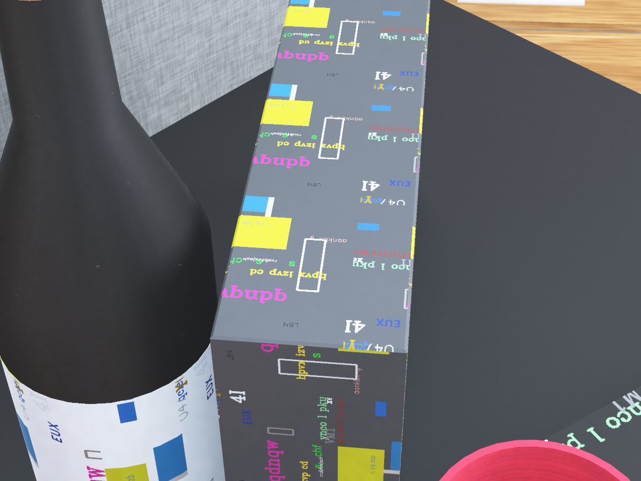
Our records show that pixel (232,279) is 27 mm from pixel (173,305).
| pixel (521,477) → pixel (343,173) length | 143 mm. |
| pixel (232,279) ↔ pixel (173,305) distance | 27 mm. |
